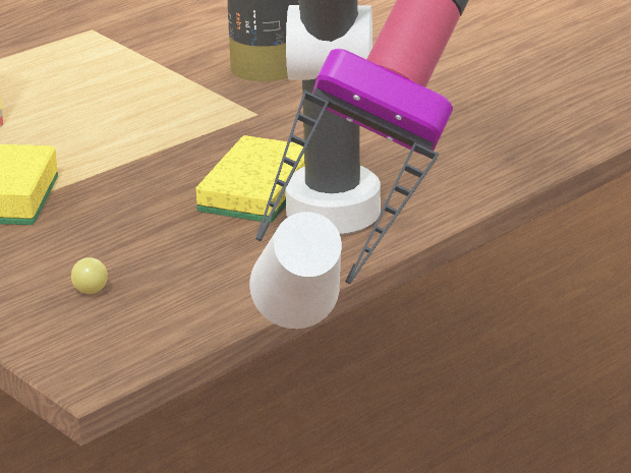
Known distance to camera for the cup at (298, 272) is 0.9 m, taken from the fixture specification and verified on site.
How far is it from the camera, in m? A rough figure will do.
0.9 m
